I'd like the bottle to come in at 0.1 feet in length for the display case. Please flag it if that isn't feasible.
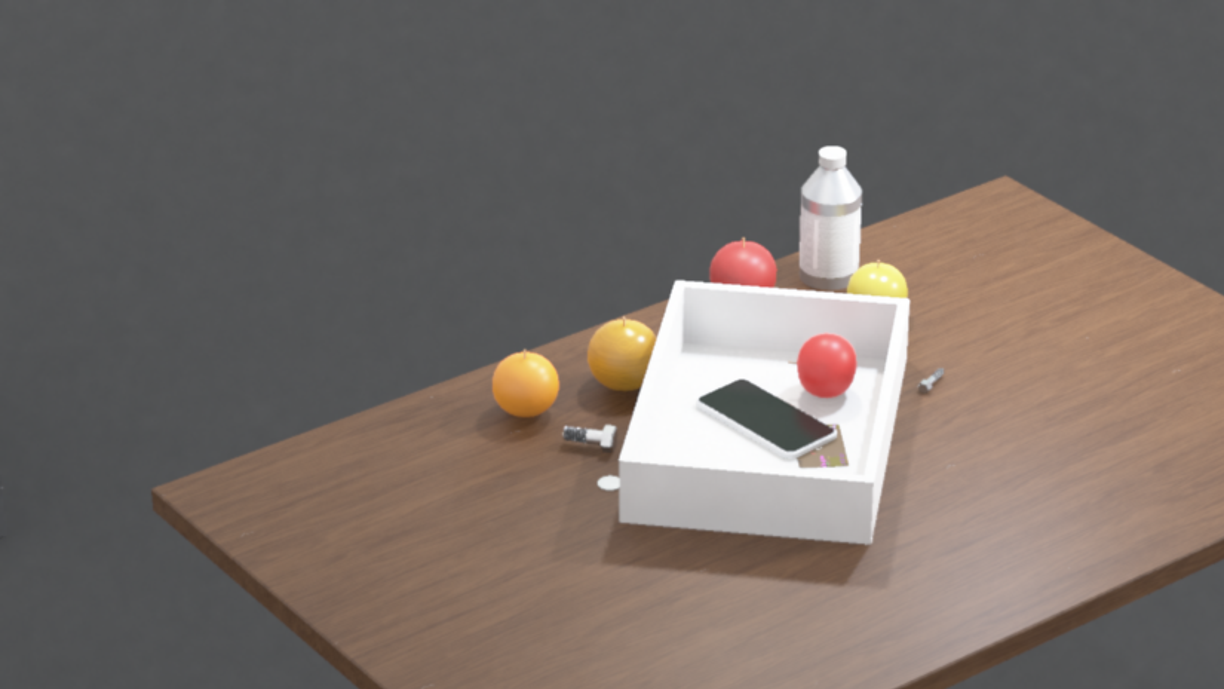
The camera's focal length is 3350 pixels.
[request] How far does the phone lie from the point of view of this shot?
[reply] It's roughly 11.8 feet from the lens.
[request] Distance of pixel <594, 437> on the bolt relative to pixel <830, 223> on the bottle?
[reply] Just about 1.5 feet.
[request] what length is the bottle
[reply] It comes to about 0.5 feet.
